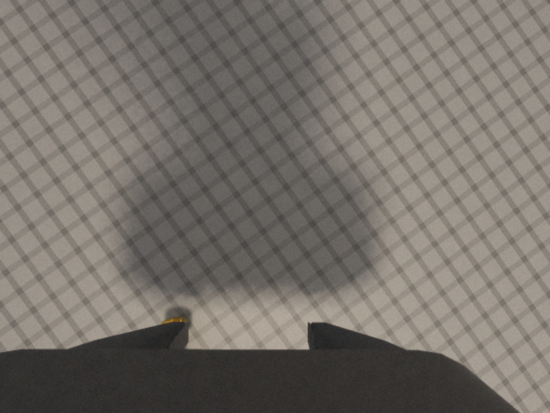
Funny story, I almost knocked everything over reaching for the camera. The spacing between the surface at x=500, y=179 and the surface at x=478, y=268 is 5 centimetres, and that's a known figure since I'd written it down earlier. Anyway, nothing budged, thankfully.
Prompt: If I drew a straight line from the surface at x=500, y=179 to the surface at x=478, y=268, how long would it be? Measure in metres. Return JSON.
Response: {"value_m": 0.05}

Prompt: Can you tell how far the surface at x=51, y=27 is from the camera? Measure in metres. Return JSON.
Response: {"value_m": 0.129}

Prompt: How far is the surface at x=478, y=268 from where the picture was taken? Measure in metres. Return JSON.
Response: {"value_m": 0.135}

